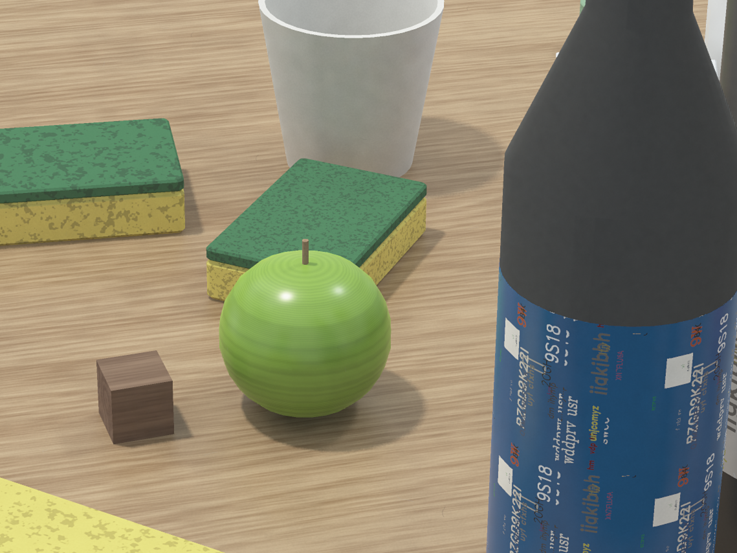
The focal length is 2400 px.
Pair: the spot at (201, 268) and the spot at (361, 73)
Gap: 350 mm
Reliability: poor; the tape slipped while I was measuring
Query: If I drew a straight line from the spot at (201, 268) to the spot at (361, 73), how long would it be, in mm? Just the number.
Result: 118
